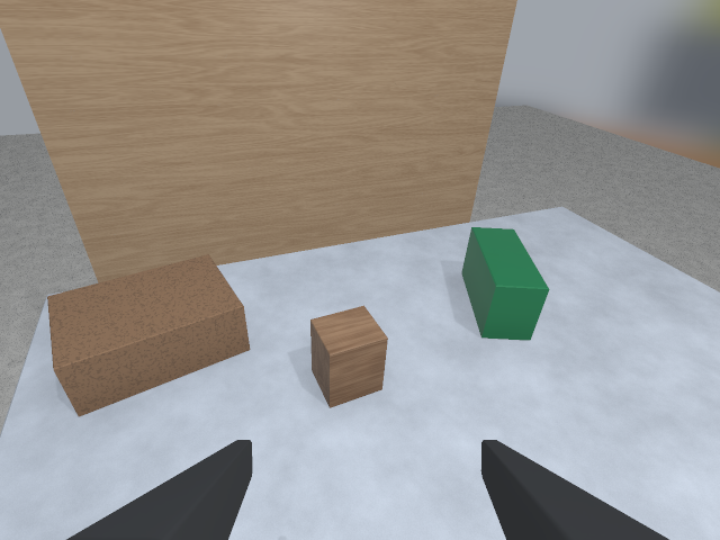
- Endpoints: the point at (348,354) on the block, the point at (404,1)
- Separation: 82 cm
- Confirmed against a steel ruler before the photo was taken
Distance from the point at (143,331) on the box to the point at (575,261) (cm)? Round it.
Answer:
71 cm
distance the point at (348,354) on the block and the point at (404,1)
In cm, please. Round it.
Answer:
82 cm
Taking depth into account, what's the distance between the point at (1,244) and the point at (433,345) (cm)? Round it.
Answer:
336 cm
